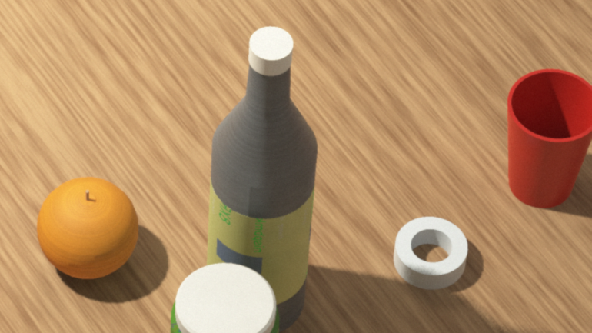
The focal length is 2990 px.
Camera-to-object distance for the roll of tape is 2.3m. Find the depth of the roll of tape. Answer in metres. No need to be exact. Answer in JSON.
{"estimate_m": 2.3}
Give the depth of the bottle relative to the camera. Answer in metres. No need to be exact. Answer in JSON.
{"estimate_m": 2.1}
